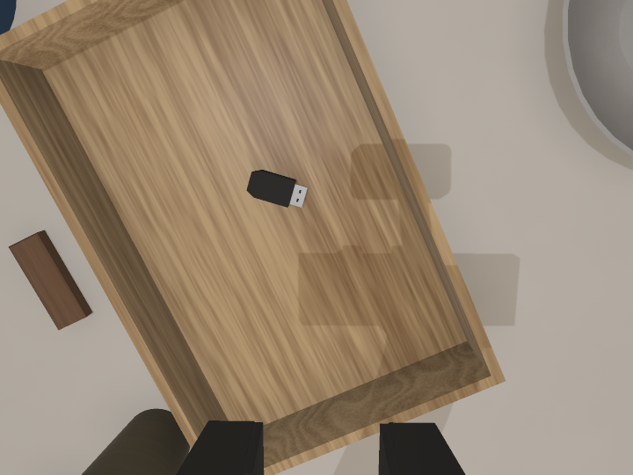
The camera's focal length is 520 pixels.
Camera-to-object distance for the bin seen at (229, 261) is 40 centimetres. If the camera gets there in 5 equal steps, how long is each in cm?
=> 8 centimetres
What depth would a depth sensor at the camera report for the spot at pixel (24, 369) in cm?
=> 42.3 centimetres
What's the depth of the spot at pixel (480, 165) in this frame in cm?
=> 38.7 centimetres
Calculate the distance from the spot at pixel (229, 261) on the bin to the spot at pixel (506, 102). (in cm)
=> 23.8 centimetres
